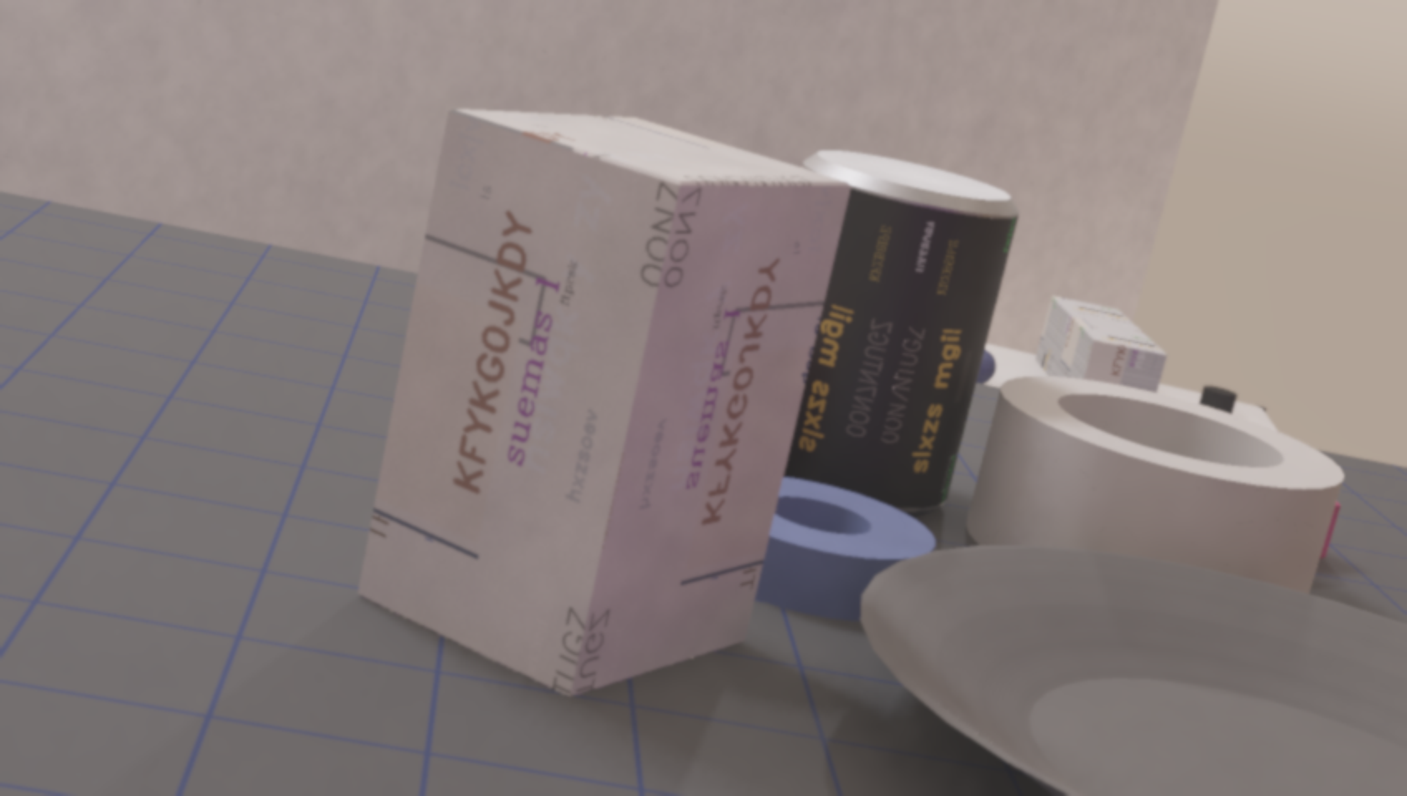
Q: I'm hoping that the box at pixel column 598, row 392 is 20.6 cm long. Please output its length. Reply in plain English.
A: It measures roughly 14.3 cm.
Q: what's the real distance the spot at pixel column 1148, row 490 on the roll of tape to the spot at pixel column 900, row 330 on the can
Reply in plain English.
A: Straight line: 9.4 cm.
